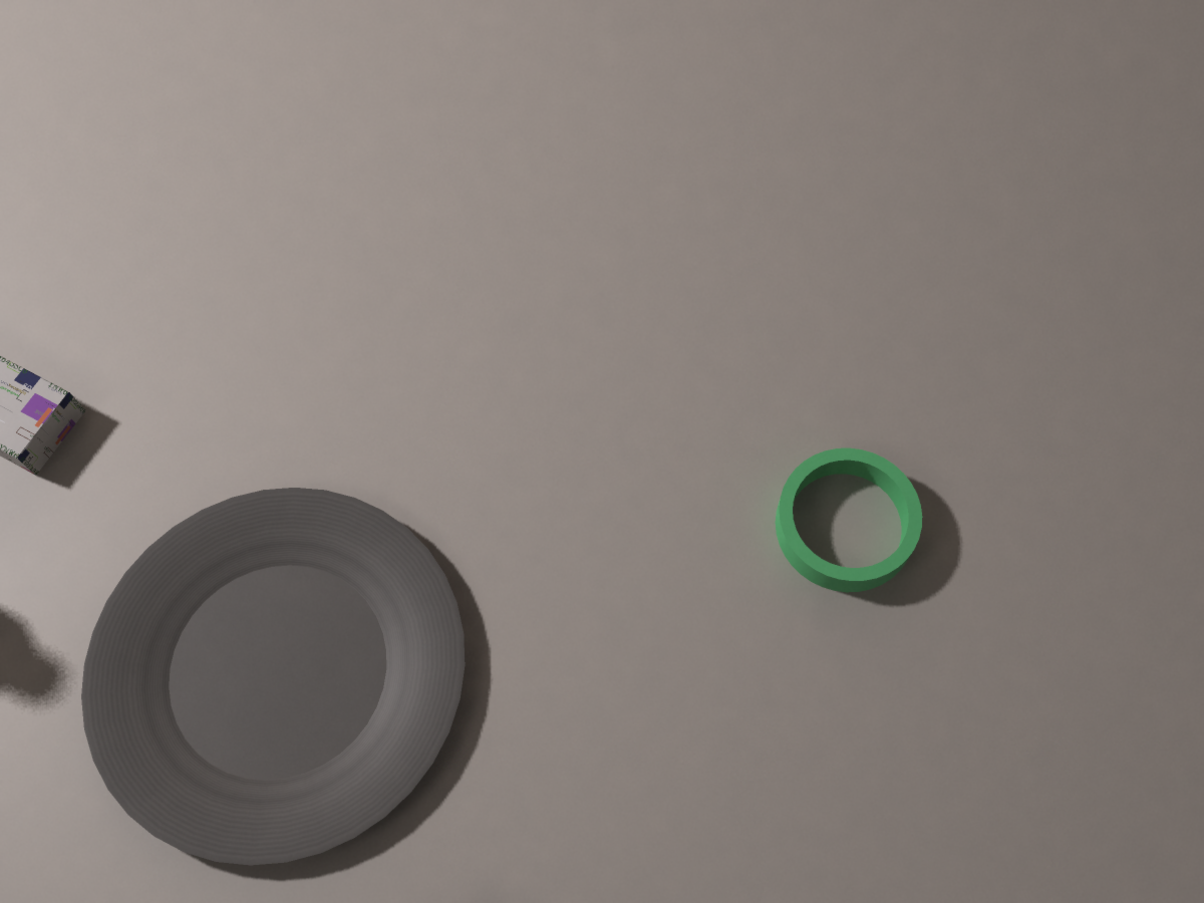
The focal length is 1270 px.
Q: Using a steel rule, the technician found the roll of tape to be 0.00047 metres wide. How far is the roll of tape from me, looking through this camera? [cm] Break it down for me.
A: 0.00047 metres can't be right, so I'll go by the picture.
Real span ≈ 9.2 cm
Edges: (783, 487), (911, 551)
Apparent span = √((911 − 783)² + (551 − 487)²) = 143 px
Depth = focal length × real span ÷ apparent span = 1270 × 9.2 ÷ 143 = 81.7 cm
